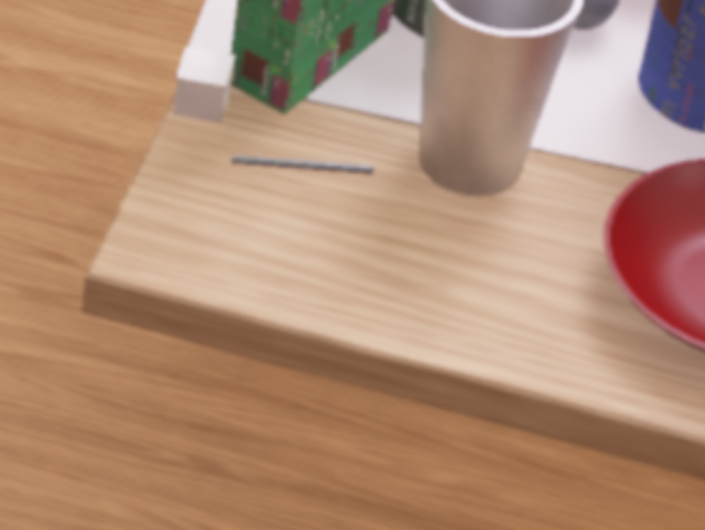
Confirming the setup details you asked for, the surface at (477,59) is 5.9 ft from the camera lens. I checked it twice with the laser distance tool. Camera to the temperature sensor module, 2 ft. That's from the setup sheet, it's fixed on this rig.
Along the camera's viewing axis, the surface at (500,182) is 6.2 ft out.
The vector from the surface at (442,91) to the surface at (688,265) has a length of 0.6 ft.
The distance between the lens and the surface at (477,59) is 5.9 ft.
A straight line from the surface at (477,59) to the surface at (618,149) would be 0.6 ft long.
